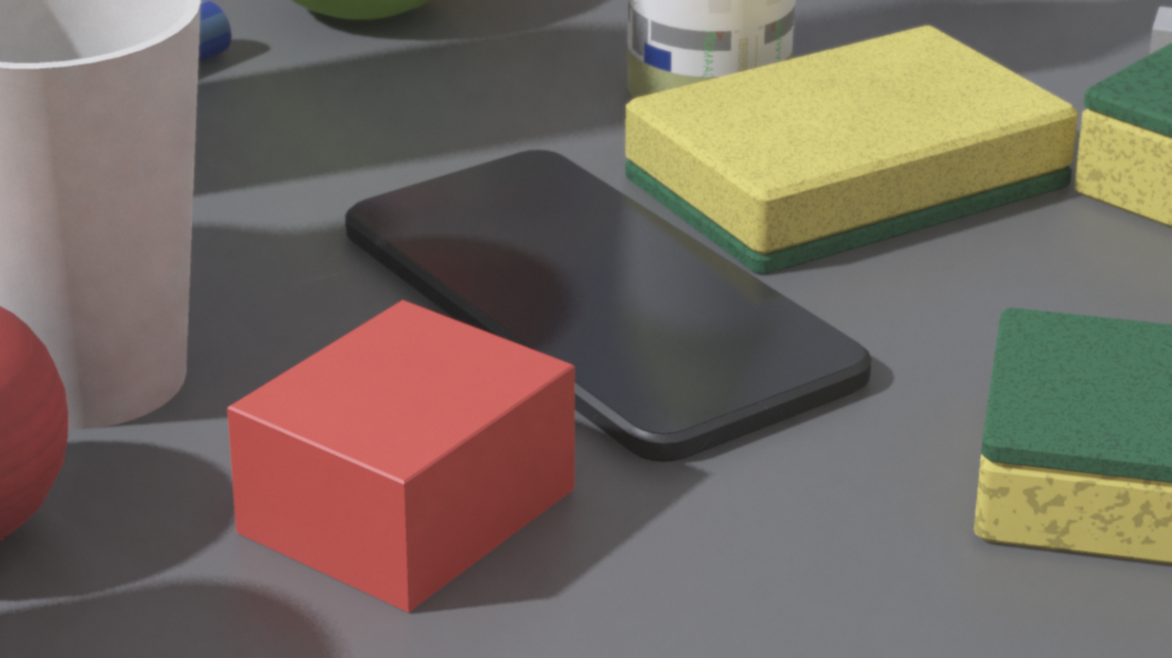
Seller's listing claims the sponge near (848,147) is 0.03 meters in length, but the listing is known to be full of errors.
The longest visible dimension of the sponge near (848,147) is 0.12 meters.
